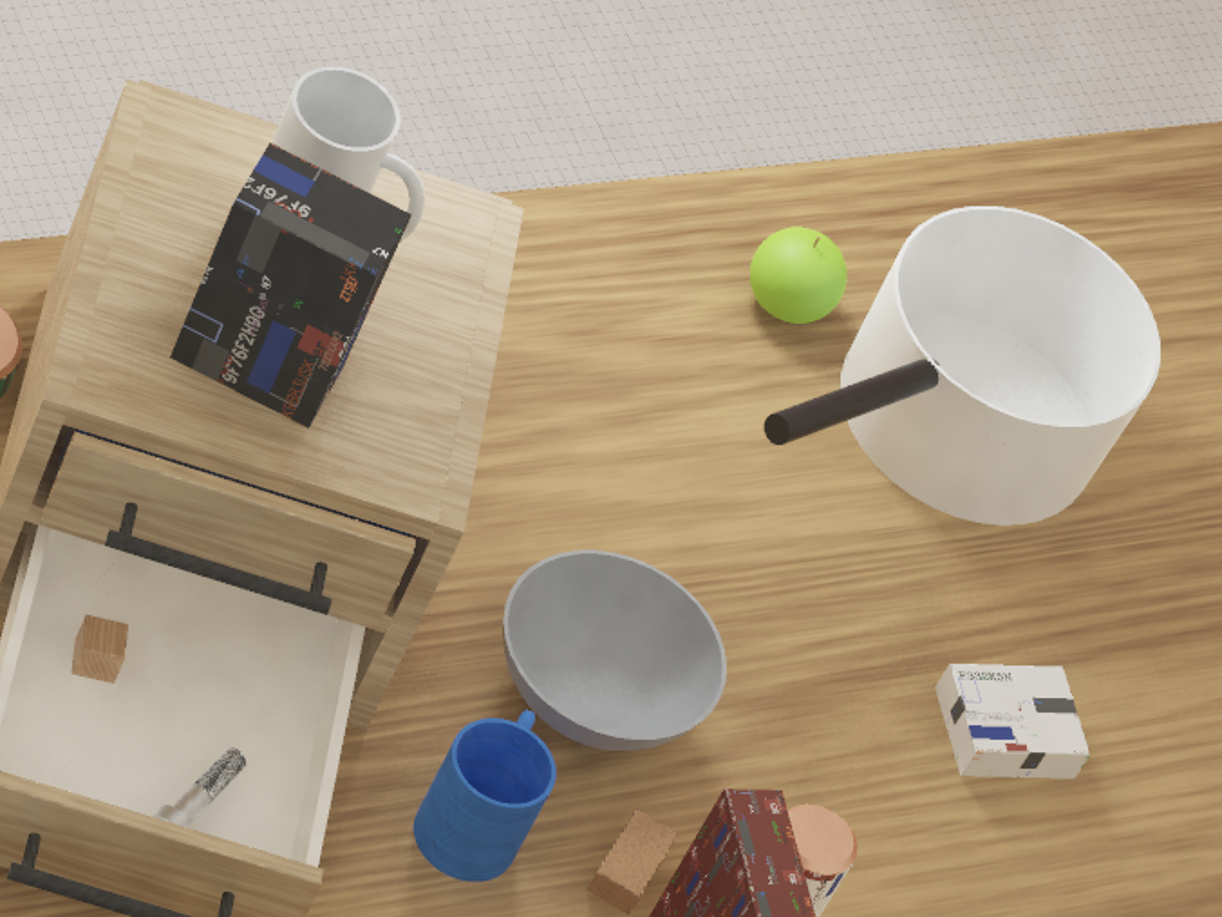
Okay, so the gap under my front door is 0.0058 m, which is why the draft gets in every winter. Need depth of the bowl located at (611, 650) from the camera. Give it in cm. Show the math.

Physical span ~ 14.5 cm
Opposite edges: (505, 650), (723, 650)
Span in pixels = 723 - 505 = 218 px
Focal length ~ 5330 px
Distance from the camera = focal length * physical span / span in pixels = 5330 * 14.5 / 218 = 354.5 cm
